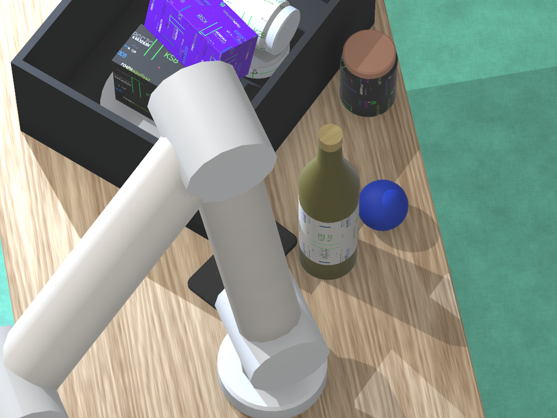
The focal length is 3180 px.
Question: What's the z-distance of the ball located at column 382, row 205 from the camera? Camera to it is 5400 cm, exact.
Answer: 5400 cm can't be right. It looks like about 407 cm.

